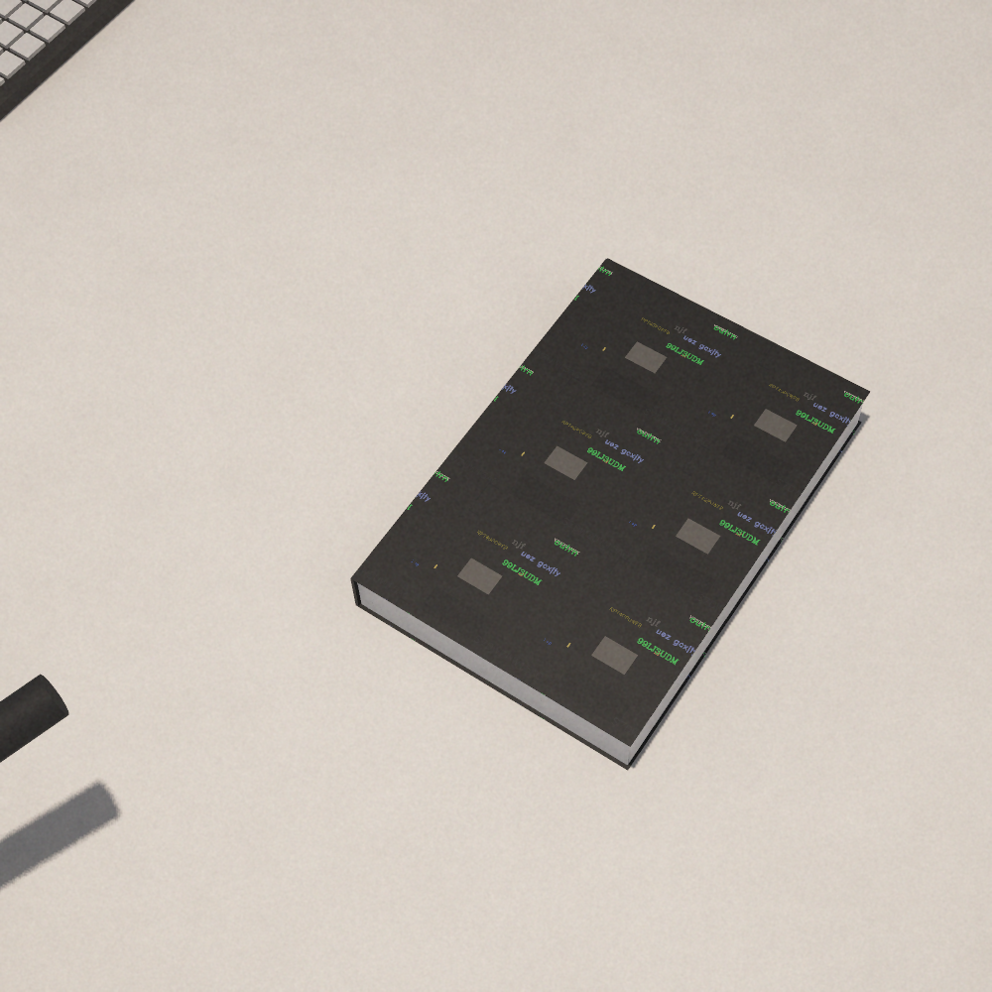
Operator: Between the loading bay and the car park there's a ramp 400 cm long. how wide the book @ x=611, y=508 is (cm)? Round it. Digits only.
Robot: 17
